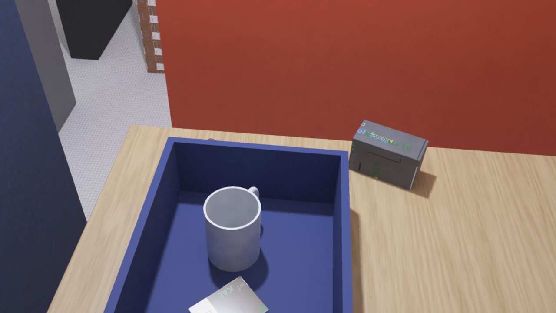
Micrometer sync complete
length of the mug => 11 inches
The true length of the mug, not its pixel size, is 11 inches.
